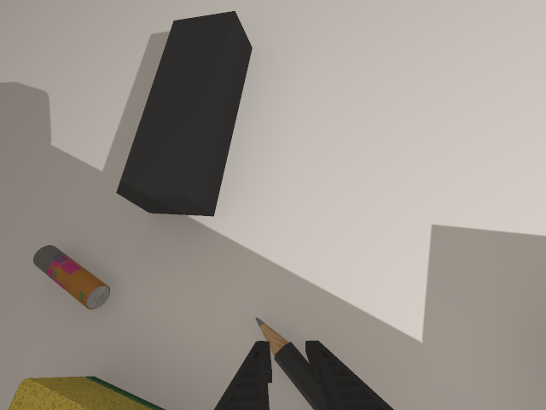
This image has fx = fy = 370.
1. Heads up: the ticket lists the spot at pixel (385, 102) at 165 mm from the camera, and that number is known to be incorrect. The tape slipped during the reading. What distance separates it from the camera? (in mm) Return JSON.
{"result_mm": 194}
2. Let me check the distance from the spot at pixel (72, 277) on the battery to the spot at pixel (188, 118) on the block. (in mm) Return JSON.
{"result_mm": 103}
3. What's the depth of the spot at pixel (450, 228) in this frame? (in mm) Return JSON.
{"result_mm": 160}
